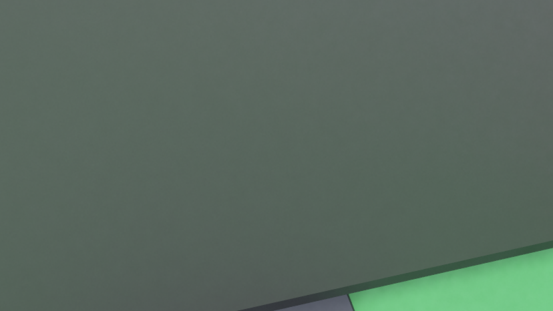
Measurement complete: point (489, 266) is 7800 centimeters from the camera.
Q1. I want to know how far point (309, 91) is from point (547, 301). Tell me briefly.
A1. Estimated: 34 centimeters.

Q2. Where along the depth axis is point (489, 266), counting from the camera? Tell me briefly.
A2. That 7800 centimeters doesn't fit this picture. I'd estimate 68.7 centimeters.

